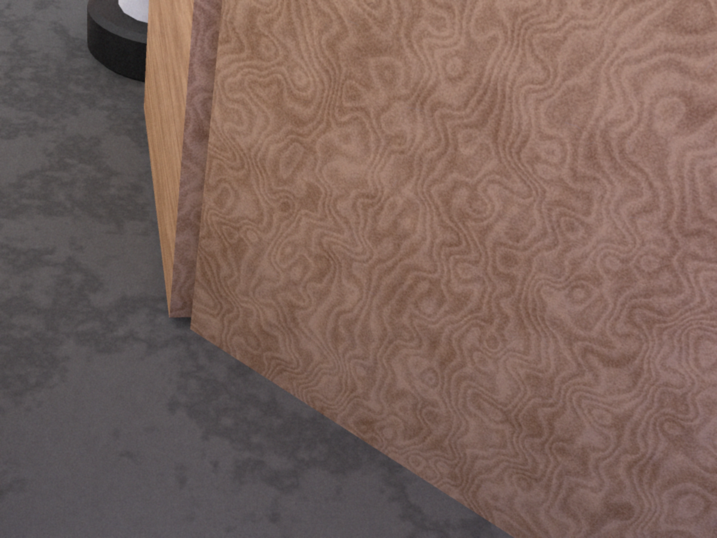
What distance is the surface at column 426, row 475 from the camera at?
Roughly 41.8 centimetres

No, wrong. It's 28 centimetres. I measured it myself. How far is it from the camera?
28 centimetres

